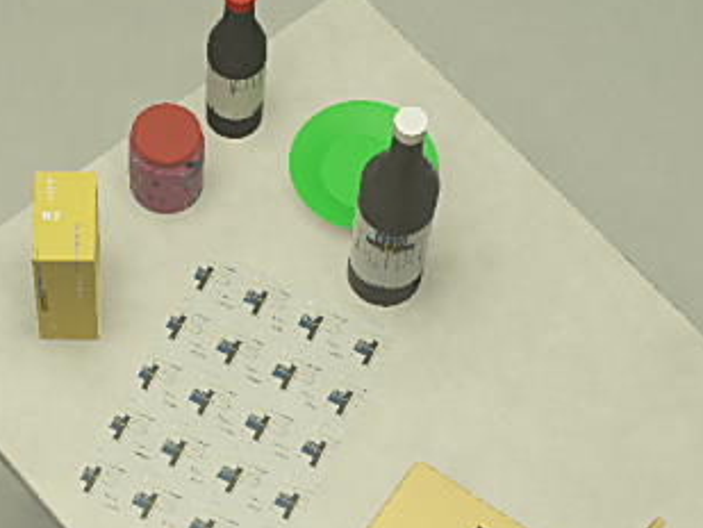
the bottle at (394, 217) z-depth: 230 centimeters.
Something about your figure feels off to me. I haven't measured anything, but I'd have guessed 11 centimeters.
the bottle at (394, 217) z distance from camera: 230 centimeters.
